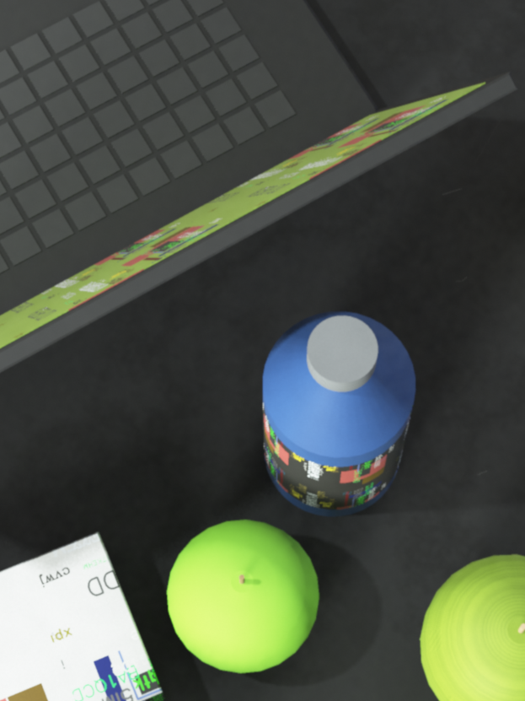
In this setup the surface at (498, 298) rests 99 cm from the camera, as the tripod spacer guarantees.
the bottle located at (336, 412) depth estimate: 83 cm
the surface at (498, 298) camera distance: 99 cm
